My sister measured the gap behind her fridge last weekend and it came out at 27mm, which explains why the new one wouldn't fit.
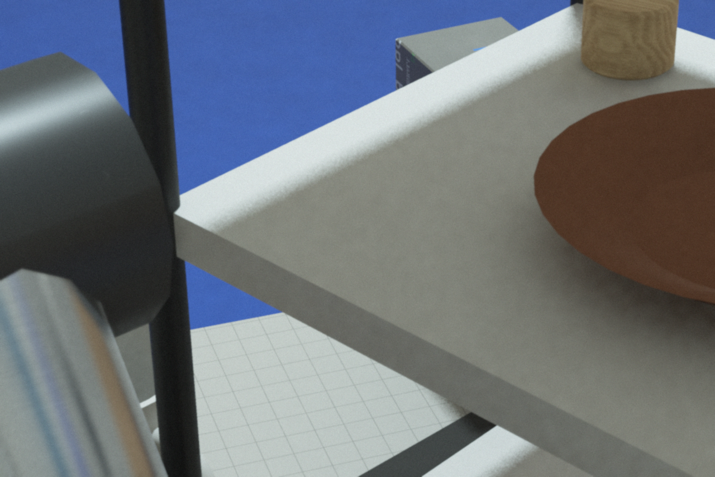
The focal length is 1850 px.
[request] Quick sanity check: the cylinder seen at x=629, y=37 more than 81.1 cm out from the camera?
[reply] No
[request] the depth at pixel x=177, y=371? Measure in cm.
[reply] 66.3 cm
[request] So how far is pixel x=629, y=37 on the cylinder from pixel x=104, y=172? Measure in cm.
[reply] 33 cm
